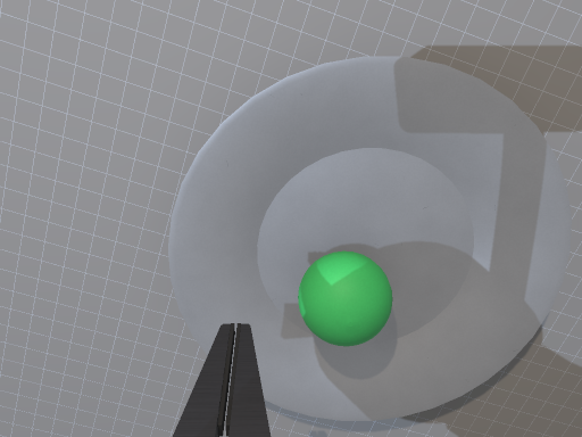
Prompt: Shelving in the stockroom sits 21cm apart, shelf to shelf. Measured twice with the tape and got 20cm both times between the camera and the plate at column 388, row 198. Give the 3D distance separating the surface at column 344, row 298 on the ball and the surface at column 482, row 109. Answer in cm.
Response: 8.3 cm

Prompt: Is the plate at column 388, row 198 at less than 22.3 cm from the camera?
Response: yes

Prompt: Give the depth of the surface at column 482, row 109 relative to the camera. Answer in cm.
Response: 17.9 cm

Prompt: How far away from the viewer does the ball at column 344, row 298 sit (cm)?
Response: 17.8 cm

